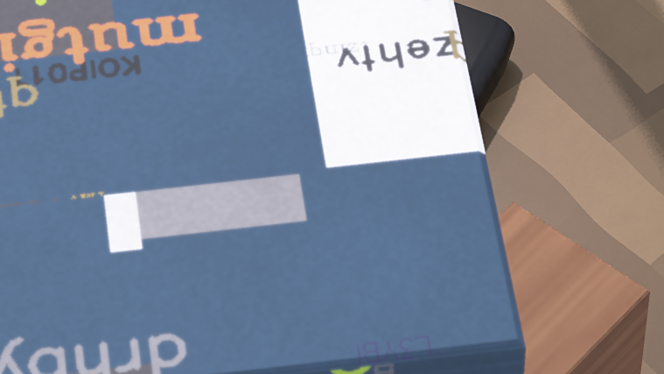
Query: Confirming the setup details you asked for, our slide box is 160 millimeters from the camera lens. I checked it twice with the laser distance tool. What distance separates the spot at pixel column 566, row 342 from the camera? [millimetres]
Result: Approximately 514 millimeters.
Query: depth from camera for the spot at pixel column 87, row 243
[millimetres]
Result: Approximately 366 millimeters.
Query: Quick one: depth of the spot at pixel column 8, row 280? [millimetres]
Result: Approximately 363 millimeters.
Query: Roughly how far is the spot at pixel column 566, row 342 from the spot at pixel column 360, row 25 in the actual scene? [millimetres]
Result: Approximately 140 millimeters.
